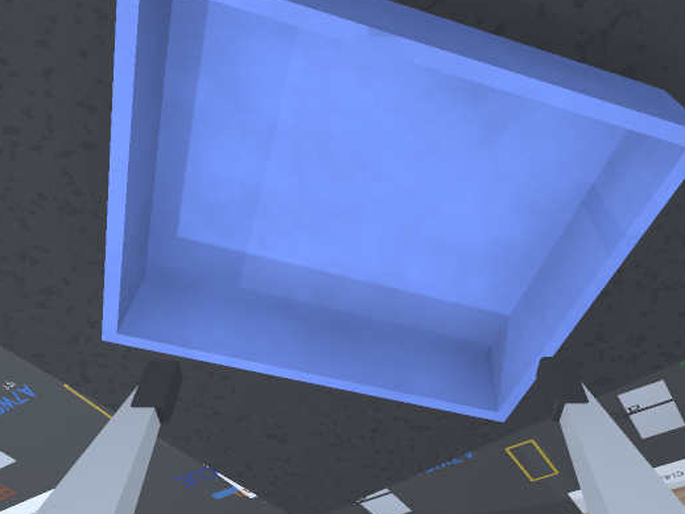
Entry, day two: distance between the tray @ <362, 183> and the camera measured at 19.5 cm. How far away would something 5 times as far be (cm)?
97.5 cm
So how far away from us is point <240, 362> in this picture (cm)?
About 20.9 cm
